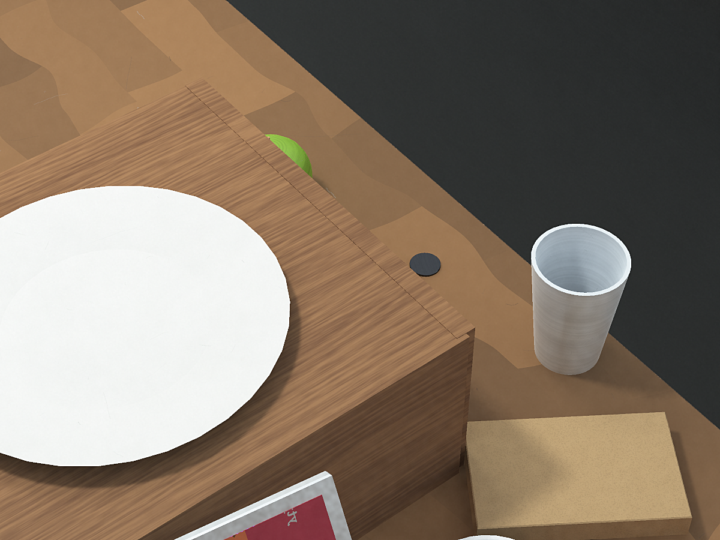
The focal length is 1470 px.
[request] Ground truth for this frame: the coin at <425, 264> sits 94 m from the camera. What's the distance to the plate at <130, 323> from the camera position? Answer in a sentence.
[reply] It's 0.943 m away.
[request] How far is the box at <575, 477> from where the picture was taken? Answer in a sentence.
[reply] It's 1.02 m away.
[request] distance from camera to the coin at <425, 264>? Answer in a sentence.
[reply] That 94 m doesn't fit this picture. I'd estimate 1.187 m.
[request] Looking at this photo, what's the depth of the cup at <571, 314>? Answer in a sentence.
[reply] It's roughly 1.049 m from the lens.
